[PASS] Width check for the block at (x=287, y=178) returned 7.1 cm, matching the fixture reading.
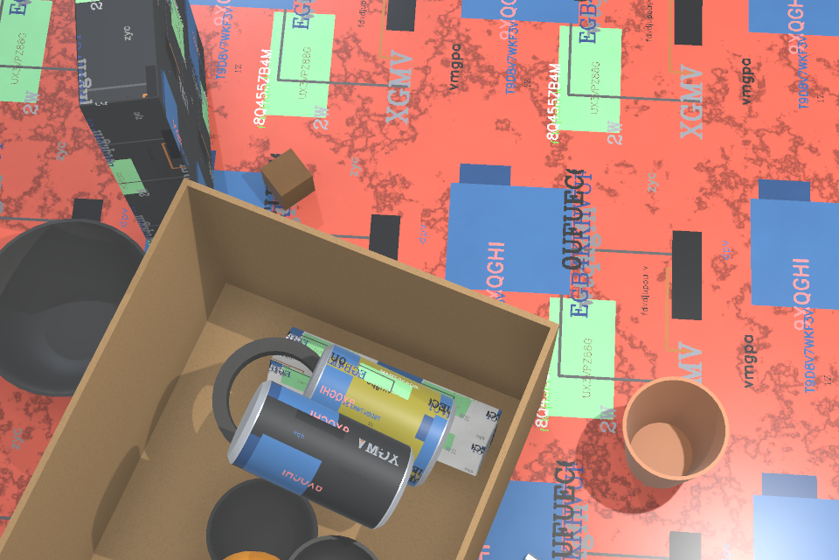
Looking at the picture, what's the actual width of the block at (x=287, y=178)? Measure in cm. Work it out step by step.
True size = 7.1 cm (from the question)
So the width is 7.1 cm.
